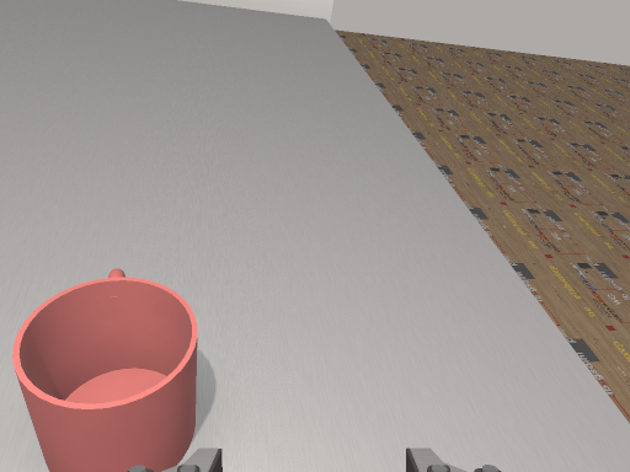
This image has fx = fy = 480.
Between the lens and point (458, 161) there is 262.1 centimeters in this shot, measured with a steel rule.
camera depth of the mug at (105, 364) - 34 centimeters
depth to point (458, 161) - 262.1 centimeters
